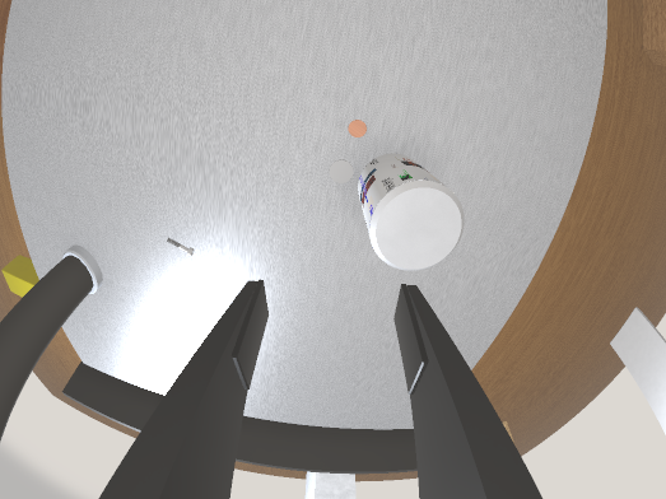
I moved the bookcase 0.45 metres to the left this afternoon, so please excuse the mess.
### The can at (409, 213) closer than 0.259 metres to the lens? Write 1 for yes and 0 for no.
1

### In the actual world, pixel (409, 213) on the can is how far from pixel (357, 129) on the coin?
Close to 0.121 metres.

